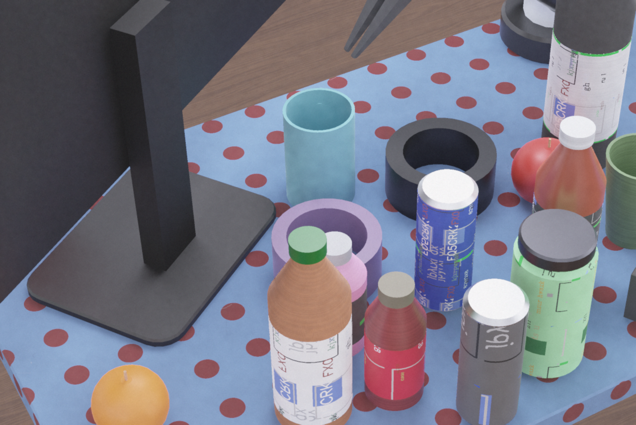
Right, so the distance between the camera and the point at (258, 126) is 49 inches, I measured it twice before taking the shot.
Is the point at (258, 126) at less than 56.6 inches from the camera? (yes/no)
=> yes
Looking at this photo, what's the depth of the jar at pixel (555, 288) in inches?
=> 37.4
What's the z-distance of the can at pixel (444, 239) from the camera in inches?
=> 39.9
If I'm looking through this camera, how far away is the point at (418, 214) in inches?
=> 40.1
